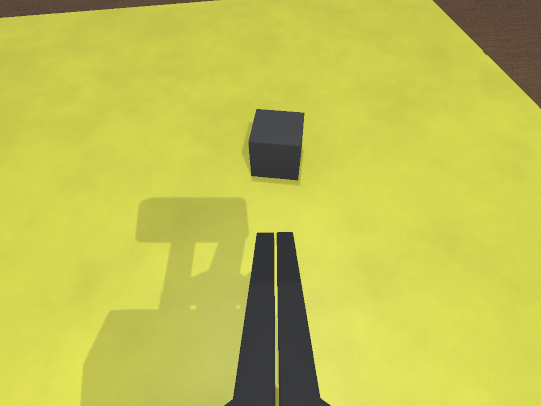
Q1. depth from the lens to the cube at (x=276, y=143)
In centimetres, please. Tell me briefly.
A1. Approximately 24.5cm.

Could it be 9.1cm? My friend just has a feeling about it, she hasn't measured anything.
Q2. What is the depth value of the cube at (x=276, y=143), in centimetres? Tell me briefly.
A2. 24.5cm from the camera.

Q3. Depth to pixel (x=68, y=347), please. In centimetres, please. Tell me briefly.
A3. Roughly 20.3cm from the viewpoint.

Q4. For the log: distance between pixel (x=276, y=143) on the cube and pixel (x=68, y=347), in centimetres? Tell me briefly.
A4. Roughly 17.5cm.

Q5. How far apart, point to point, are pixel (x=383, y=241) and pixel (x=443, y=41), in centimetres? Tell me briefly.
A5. Straight line: 28.3cm.

